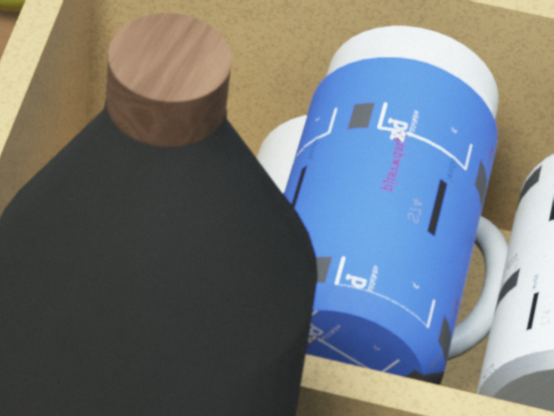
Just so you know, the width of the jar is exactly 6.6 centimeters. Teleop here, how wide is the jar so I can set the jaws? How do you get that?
Real span ≈ 6.6 cm (given)
There's nothing to calculate: the width is 6.6 cm.
